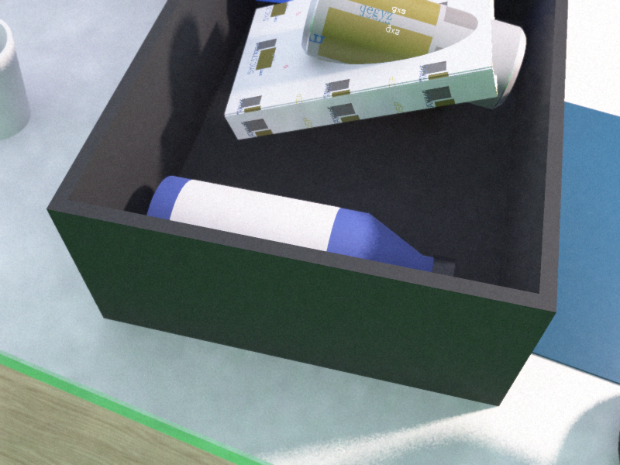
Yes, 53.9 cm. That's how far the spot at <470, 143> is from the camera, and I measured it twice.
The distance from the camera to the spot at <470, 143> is 53.9 cm.
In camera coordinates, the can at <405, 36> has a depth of 41.4 cm.
